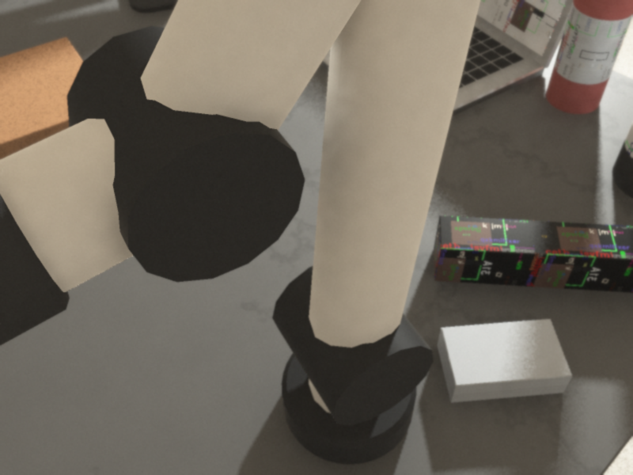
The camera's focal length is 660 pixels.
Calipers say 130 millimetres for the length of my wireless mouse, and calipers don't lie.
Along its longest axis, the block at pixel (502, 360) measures 92 millimetres.
